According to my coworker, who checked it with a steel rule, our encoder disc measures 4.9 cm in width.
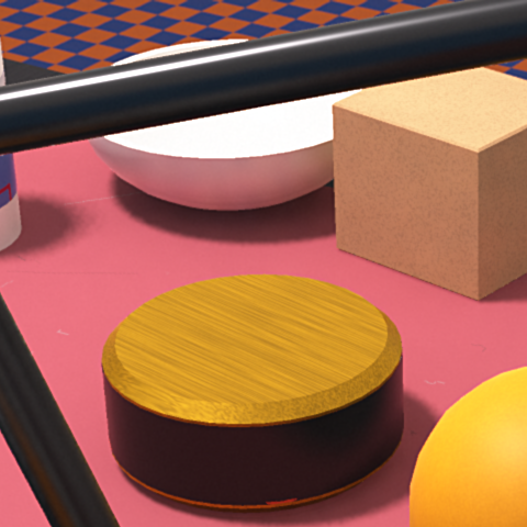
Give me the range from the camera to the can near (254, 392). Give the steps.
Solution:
Physical span ≈ 8.3 cm
Edges: (104, 396), (401, 390)
Span in pixels = √((401 - 104)² + (396 - 390)²) = 297 px
Focal length ≈ 2260 px
Distance from the camera = focal length · physical span / span in pixels = 2260 · 8.3 / 297 = 63.2 cm
